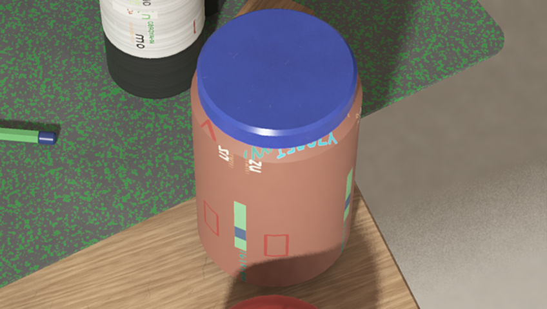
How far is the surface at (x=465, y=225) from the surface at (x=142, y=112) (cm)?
The segment joining the surface at (x=465, y=225) and the surface at (x=142, y=112) has a length of 103.3 centimetres.
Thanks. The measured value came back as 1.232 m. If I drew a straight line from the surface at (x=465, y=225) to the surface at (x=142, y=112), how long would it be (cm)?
The distance from the surface at (x=465, y=225) to the surface at (x=142, y=112) is 123.2 centimetres.
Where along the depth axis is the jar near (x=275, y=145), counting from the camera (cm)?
Seen from the camera, the jar near (x=275, y=145) lies at a depth of 94.9 centimetres.
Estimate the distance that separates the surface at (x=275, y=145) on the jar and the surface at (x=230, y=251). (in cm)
A straight line from the surface at (x=275, y=145) on the jar to the surface at (x=230, y=251) would be 12.8 centimetres long.
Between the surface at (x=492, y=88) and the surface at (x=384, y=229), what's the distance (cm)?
Going straight from the surface at (x=492, y=88) to the surface at (x=384, y=229) covers 30.4 centimetres.
